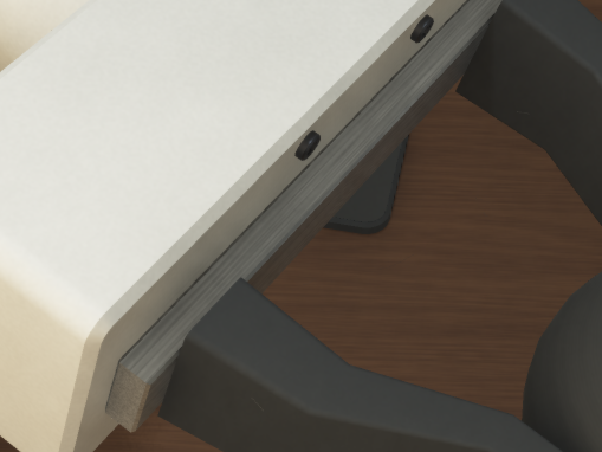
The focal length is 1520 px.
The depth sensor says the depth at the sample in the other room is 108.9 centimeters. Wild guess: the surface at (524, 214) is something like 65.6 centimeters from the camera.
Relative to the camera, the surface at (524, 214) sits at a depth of 68.9 centimeters.
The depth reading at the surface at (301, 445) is 22.7 centimeters.
